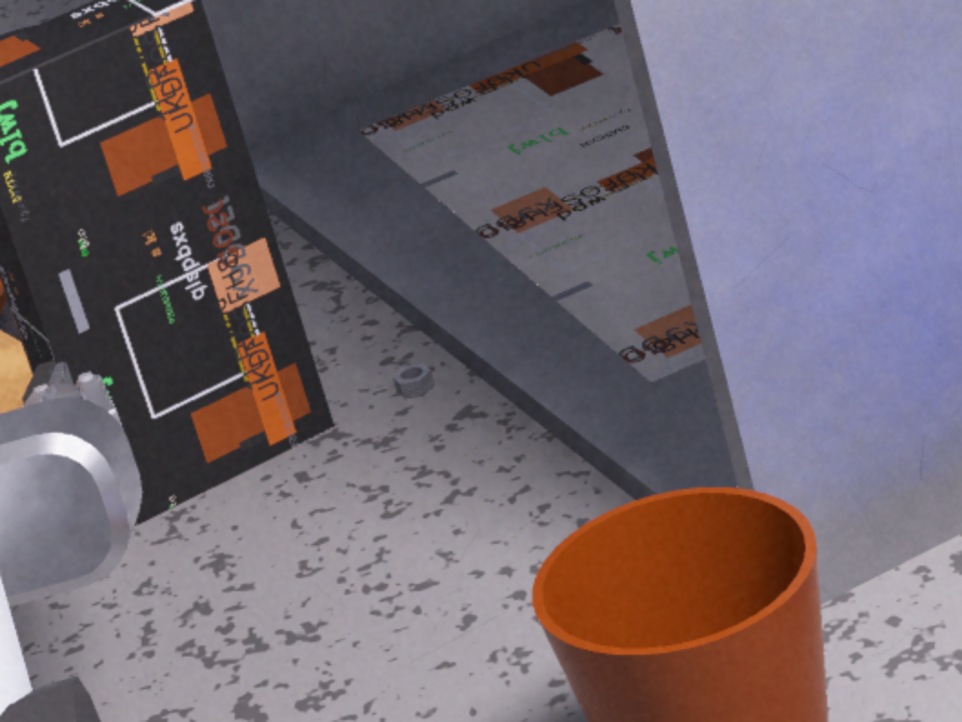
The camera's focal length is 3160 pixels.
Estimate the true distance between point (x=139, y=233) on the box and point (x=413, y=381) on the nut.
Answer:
approx. 12.6 cm
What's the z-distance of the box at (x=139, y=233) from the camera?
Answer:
approx. 110 cm
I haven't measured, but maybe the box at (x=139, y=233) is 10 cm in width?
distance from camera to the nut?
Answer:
approx. 115.9 cm
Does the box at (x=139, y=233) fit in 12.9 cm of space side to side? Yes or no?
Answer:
yes
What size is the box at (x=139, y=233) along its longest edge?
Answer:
approx. 18.1 cm
